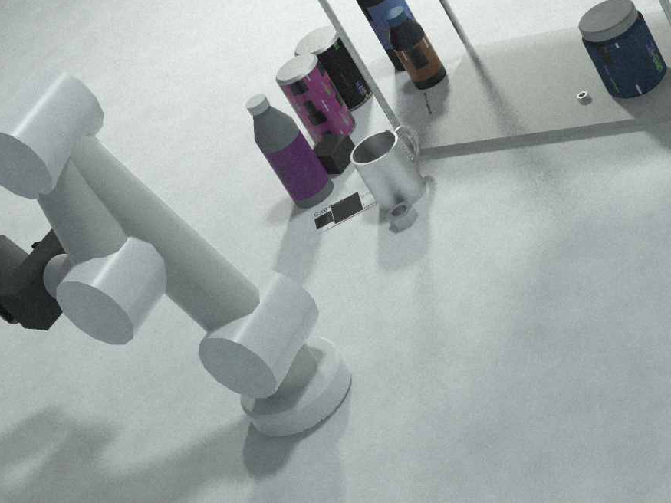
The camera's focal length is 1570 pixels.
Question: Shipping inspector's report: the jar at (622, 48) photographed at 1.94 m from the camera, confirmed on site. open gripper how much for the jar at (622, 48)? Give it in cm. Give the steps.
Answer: Depth = 194.0 cm (as stated)
Edge pixels: (593, 62), (650, 34)
Apparent size = sqrt((650 - 593)**2 + (62 - 34)**2) = 64 px
True size = depth * apparent size / focal length = 194.0 * 64 / 1570 = 7.9 cm
